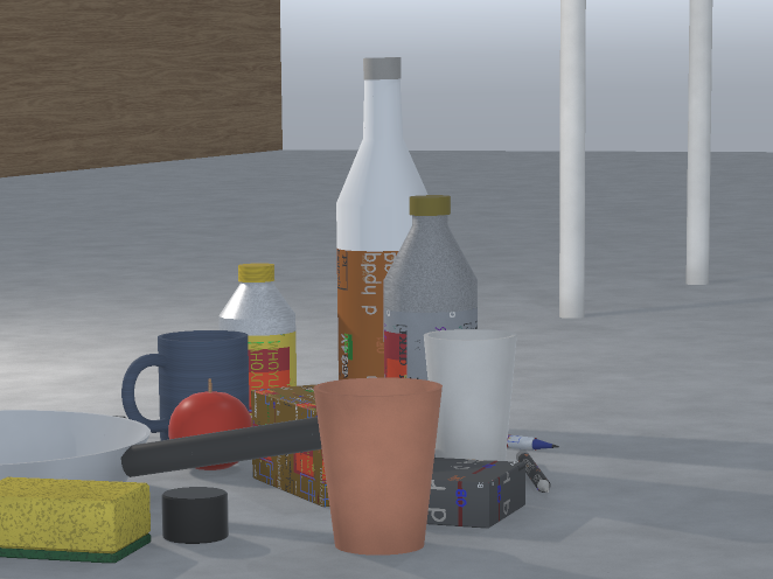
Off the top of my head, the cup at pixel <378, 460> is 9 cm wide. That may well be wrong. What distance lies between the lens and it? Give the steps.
Actual size ≈ 6.6 cm
Opposite edges: (325, 466), (432, 466)
Size in the image = 432 − 325 = 107 px
Focal length ≈ 2330 px
Depth = focal length × actual size ÷ size in the image = 2330 × 6.6 ÷ 107 = 143.7 cm
